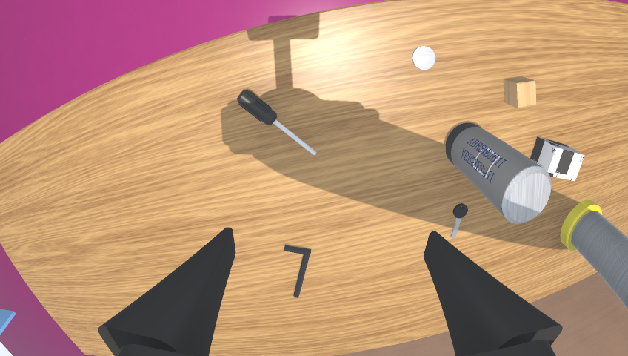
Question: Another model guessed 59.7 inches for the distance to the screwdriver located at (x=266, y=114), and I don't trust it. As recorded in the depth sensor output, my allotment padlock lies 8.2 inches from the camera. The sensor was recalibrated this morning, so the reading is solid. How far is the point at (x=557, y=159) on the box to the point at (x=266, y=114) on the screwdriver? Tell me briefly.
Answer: About 13.5 inches.

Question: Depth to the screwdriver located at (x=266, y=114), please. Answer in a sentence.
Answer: The screwdriver located at (x=266, y=114) sits about 11.8 inches away.

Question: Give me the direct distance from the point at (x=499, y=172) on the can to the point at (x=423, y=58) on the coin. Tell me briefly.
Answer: Straight line: 5.5 inches.

